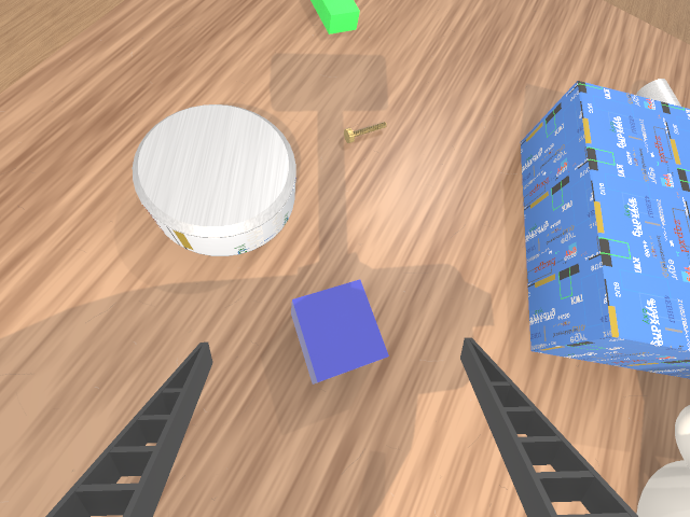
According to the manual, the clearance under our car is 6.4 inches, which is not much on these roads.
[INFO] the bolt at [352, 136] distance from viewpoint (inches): 9.7
